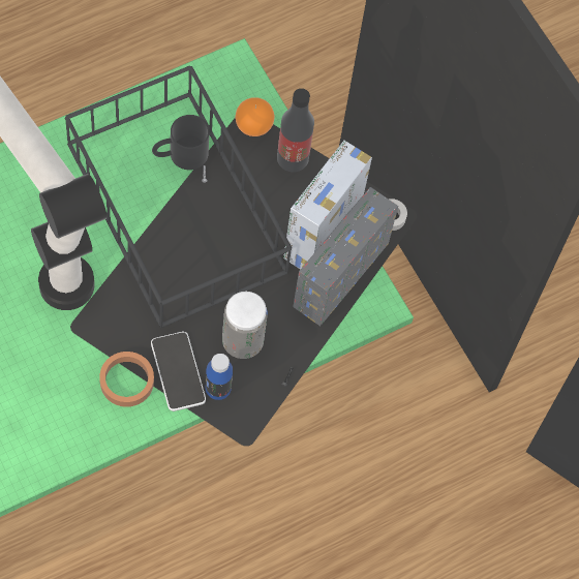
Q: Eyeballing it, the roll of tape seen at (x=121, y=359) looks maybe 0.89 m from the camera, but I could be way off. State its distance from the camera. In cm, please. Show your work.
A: True size ≈ 9.5 cm
Edges: (99, 379), (153, 379)
Size in the image = 153 − 99 = 54 px
Focal length ≈ 1800 px
Depth = focal length × true size / size in the image = 1800 × 9.5 / 54 = 316.7 cm
